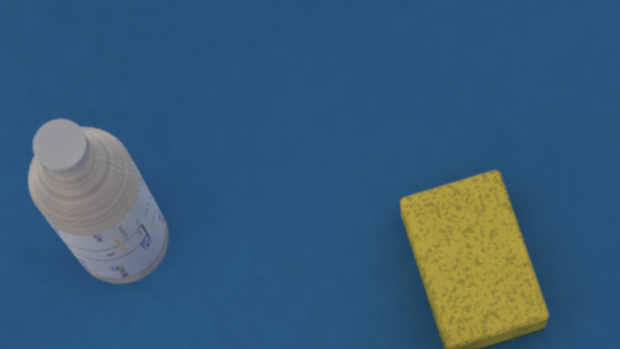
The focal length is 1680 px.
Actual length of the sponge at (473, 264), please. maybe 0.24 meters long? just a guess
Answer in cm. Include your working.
Depth ~ 109.9 cm
Edge pixels: (448, 184), (500, 343)
Size in pixels = sqrt((500 - 448)**2 + (343 - 184)**2) = 167 px
Actual size = depth * size in pixels / focal length = 109.9 * 167 / 1680 = 10.9 cm
